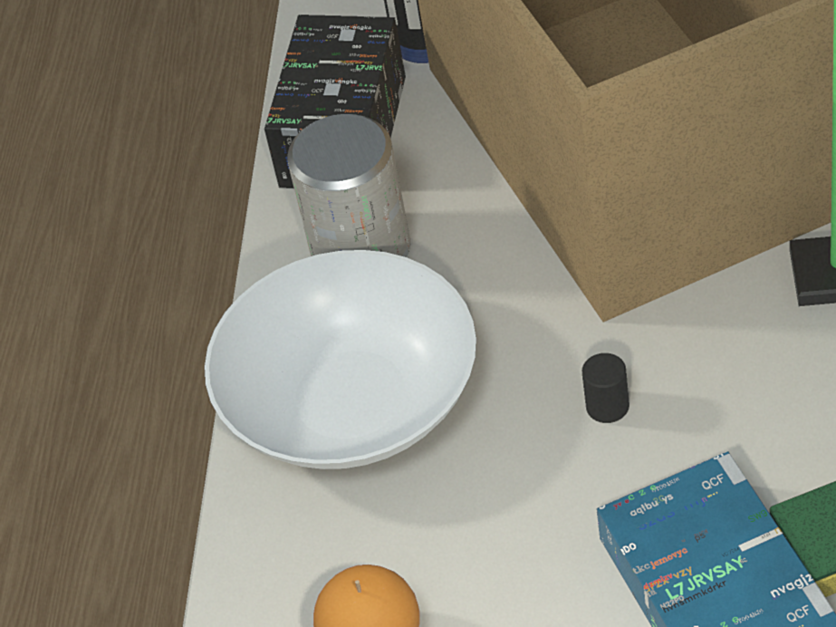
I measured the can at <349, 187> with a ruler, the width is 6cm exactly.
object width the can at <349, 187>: 6cm.
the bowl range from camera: 133cm.
